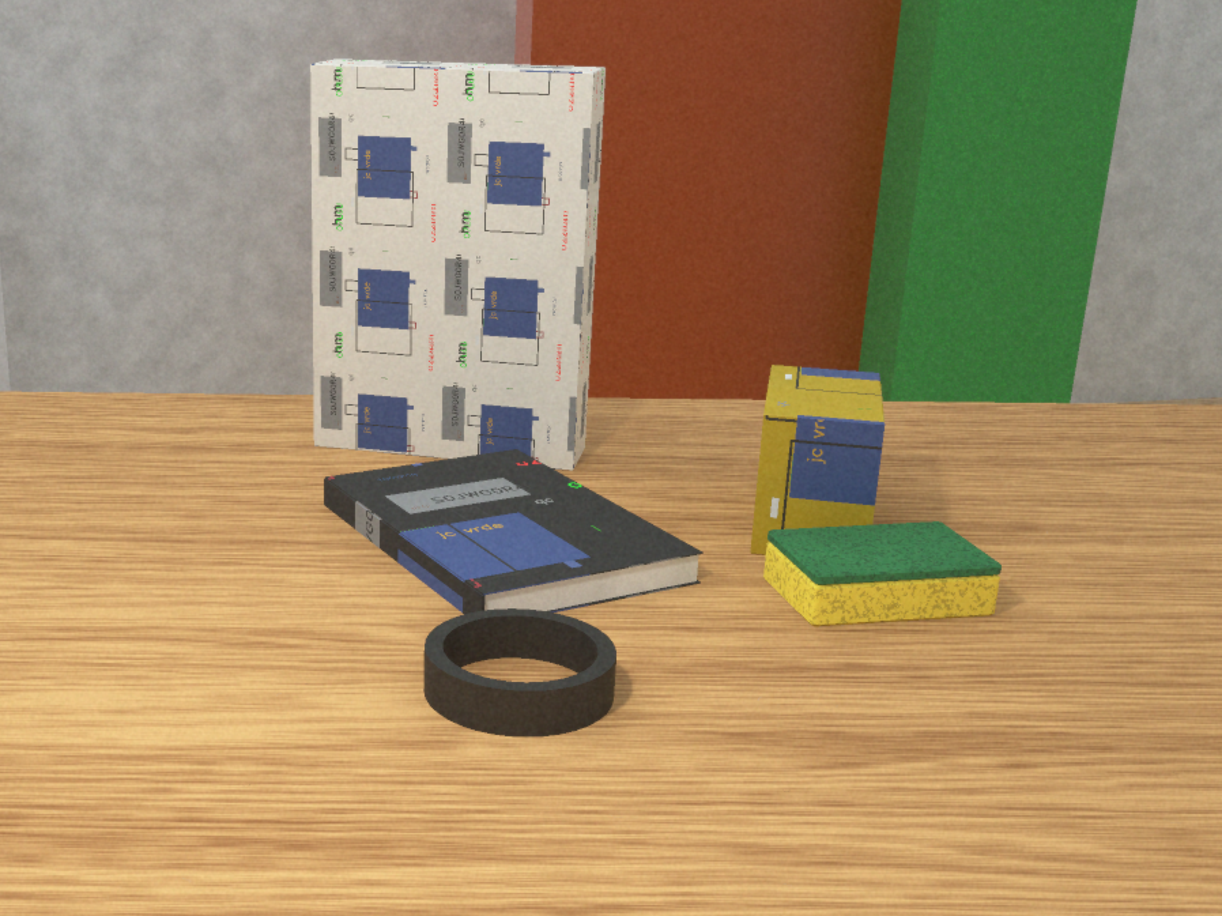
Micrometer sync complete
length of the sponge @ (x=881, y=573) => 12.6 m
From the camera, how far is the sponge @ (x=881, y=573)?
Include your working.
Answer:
12.6 m can't be right, so I'll go by the picture.
Actual span ≈ 12.6 cm
Edge pixels: (765, 579), (1000, 567)
Span in the image = √((1000 − 765)² + (579 − 567)²) = 235 px
Focal length ≈ 1520 px
Depth = focal length × actual span / span in the image = 1520 × 12.6 / 235 = 81.5 cm
